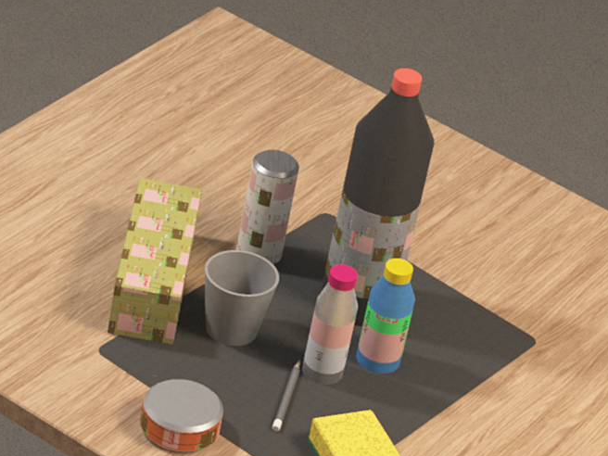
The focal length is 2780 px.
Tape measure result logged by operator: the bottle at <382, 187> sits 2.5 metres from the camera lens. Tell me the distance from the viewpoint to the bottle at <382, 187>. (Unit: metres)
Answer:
2.5 metres
